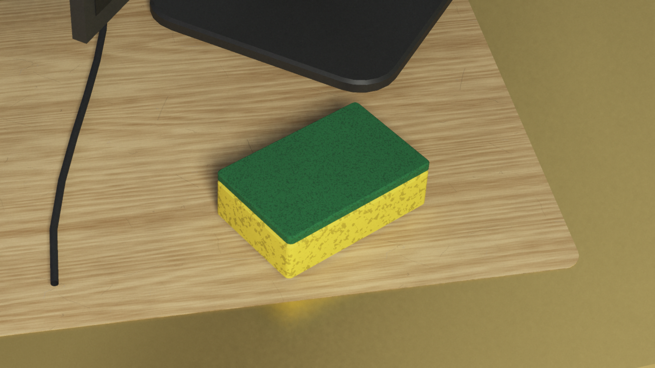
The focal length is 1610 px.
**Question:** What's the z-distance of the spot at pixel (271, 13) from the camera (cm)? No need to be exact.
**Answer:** 102 centimeters.

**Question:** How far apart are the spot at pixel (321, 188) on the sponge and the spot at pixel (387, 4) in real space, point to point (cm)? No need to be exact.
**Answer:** 20 centimeters.

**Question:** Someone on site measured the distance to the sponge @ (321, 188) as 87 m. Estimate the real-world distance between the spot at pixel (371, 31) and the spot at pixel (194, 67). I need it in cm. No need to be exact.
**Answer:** 11 centimeters.

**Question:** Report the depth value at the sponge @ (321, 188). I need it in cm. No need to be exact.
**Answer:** Roughly 87 centimeters. The 87 m figure must have the wrong number or unit.

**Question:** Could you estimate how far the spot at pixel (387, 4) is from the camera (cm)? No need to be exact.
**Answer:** 103 centimeters.

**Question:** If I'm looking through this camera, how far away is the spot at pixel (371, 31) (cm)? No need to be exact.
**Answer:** 101 centimeters.

